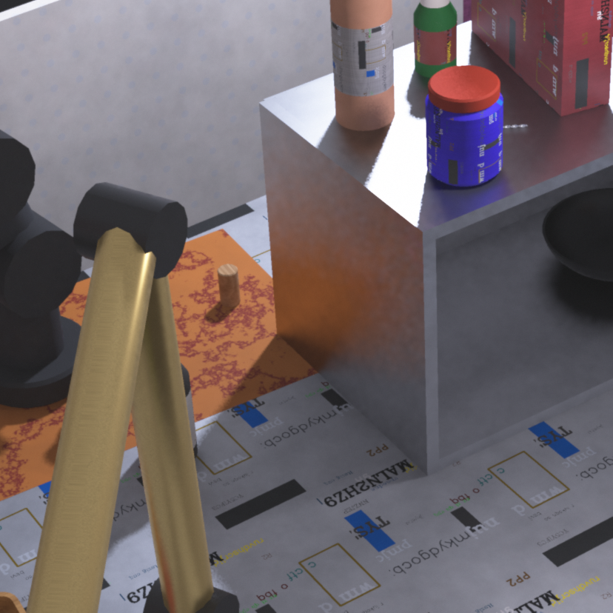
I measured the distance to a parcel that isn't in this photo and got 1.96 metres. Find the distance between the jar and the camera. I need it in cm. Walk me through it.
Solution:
True size ≈ 7.0 cm
Edges: (426, 125), (502, 125)
Size in pixels = 502 - 426 = 76 px
Focal length ≈ 1940 px
Depth = focal length * true size / size in pixels = 1940 * 7.0 / 76 = 178.7 cm
